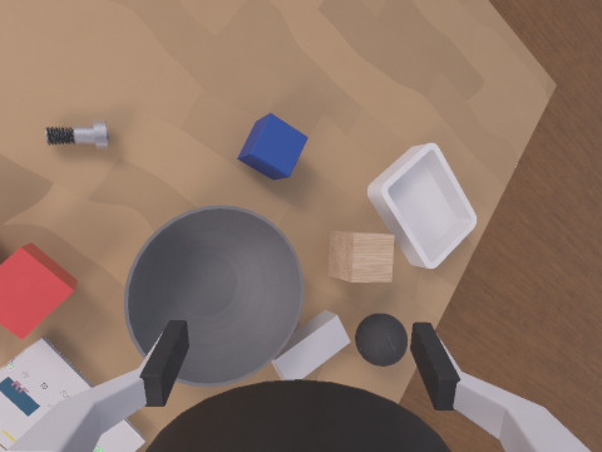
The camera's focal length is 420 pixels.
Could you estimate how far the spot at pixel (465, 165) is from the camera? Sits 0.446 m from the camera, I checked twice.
0.446 m.
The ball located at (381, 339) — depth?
0.357 m.
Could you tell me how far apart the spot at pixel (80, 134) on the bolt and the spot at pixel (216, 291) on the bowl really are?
0.15 m.
